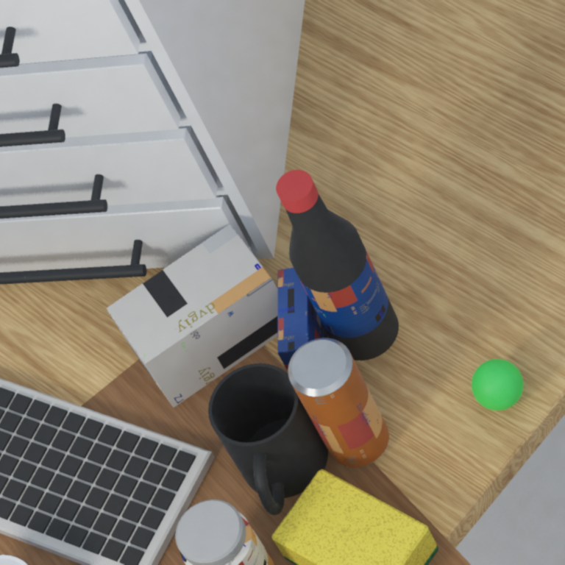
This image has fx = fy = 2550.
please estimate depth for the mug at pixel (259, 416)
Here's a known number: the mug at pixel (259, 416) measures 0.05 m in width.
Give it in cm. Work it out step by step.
Real span = 5.0 cm (from the question)
Opposite edges: (231, 457), (305, 411)
Apparent span = sqrt((305 - 231)^2 + (457 - 411)^2) = 87 px
Distance from the camera = focal length * real span / apparent span = 2550 * 5.0 / 87 = 146.6 cm
